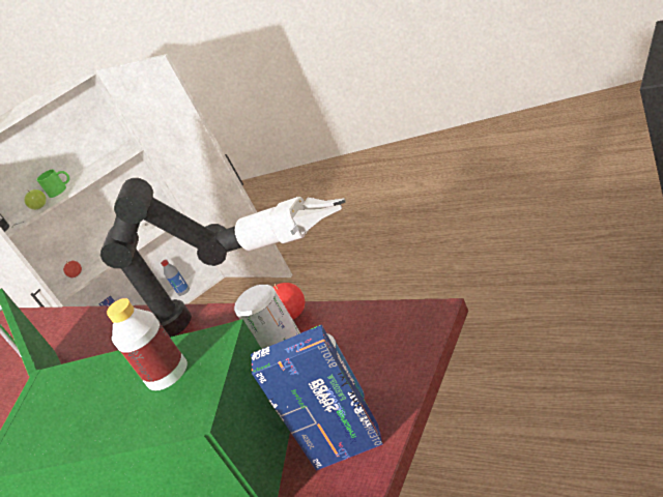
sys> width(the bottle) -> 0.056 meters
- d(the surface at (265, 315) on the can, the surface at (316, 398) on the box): 0.224 meters
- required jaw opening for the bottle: 0.056 meters
